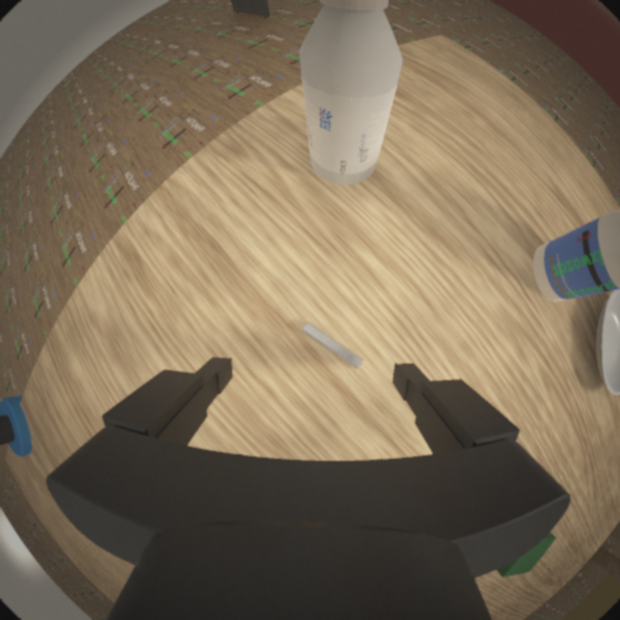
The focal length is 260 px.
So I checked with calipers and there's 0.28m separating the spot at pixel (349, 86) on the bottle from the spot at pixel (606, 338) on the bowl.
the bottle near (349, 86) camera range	0.077m.
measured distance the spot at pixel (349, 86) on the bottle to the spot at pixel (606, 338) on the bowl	0.28m.
